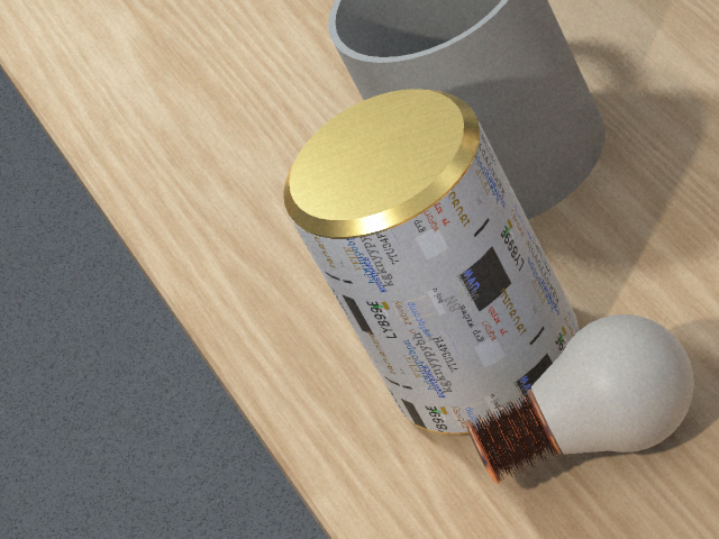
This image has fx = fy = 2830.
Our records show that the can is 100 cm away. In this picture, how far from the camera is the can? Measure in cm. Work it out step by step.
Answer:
Depth ≈ 100.0 cm, as given
So the depth is 100.0 cm.
